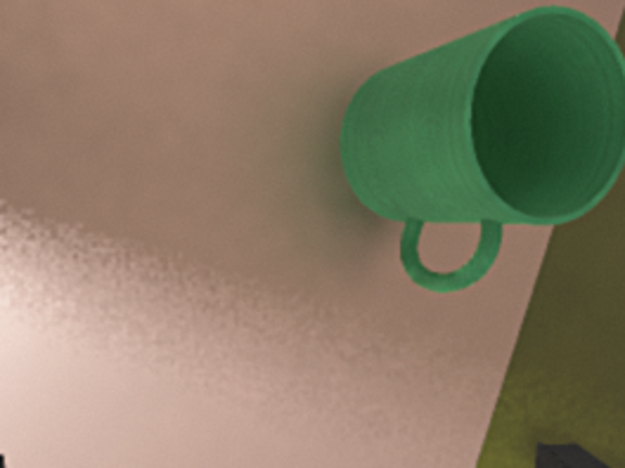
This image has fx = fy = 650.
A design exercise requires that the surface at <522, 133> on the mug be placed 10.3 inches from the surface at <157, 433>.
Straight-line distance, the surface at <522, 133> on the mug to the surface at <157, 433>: 10.1 inches.
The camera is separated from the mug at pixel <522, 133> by 14.8 inches.
